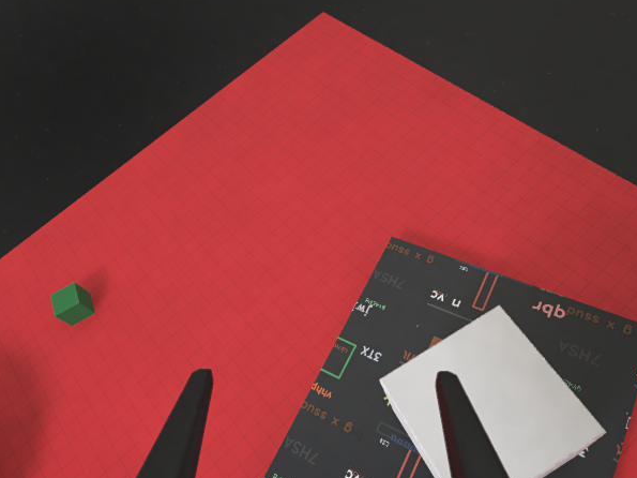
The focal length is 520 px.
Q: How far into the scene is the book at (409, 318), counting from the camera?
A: 287 mm
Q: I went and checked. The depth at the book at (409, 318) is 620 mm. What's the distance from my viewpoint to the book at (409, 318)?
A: 620 mm
